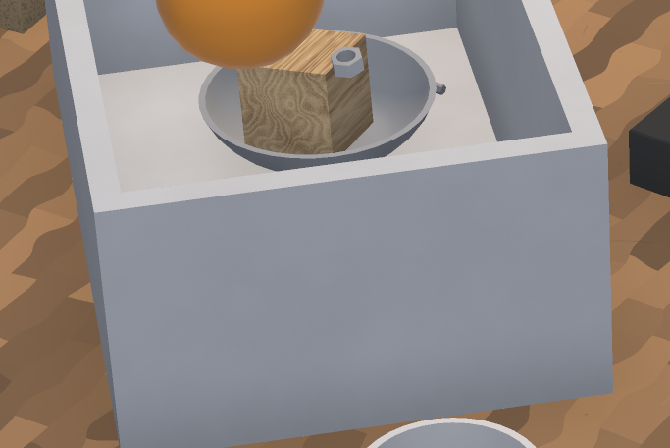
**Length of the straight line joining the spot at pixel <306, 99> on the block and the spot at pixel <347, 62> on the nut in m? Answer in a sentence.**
Measured point to point, the spot at pixel <306, 99> on the block and the spot at pixel <347, 62> on the nut are 0.03 m apart.

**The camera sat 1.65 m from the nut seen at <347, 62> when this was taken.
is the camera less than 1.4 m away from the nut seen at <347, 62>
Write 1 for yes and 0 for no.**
0

